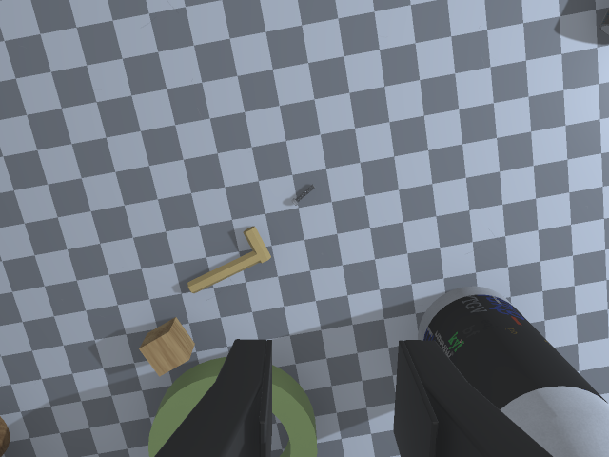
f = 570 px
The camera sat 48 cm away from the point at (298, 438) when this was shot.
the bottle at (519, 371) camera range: 35 cm
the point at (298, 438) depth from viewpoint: 48 cm
